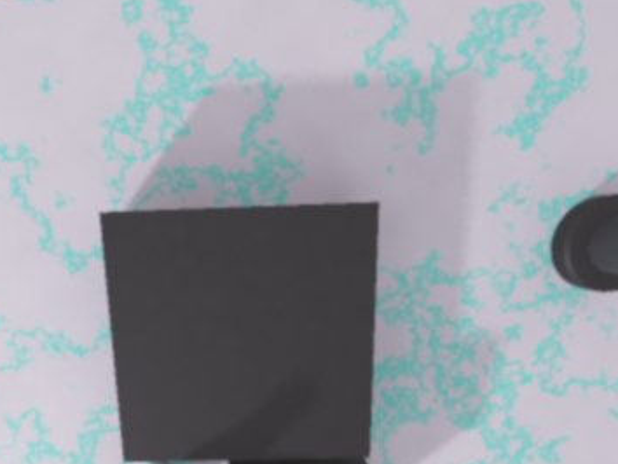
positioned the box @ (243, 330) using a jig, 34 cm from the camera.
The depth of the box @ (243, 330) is 34 cm.
